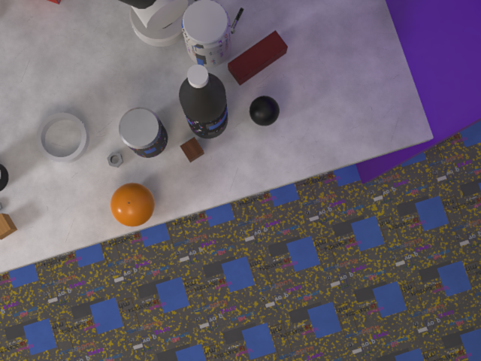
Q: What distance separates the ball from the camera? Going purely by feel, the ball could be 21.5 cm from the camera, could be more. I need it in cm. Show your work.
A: Actual size ≈ 5.4 cm
Edges: (249, 110), (279, 110)
Size in pixels = 279 - 249 = 30 px
Focal length ≈ 620 px
Distance from the camera = focal length × actual size / size in pixels = 620 × 5.4 / 30 = 111.6 cm
